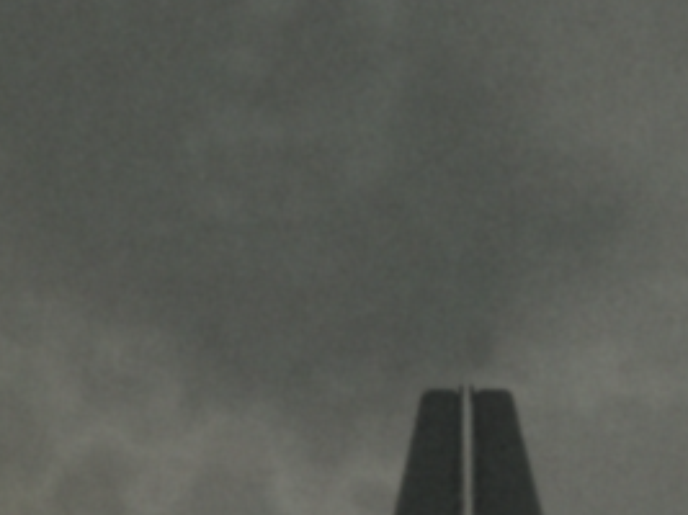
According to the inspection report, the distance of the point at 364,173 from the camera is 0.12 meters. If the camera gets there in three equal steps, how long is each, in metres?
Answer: 0.04
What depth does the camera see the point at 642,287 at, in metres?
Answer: 0.12
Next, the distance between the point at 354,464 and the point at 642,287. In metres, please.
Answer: 0.047
